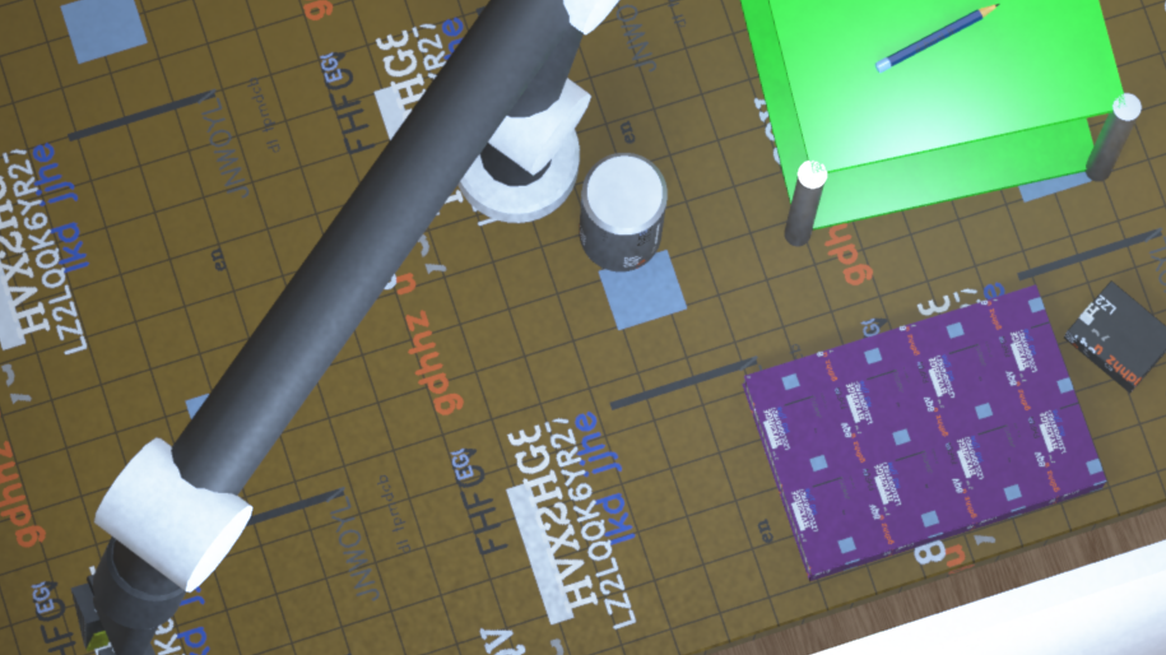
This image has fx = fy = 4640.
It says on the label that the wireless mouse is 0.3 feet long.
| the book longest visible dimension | 0.8 feet |
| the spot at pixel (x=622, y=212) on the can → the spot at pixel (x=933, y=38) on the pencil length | 0.9 feet |
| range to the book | 11.9 feet |
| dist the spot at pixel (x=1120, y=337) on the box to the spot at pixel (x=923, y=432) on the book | 0.6 feet |
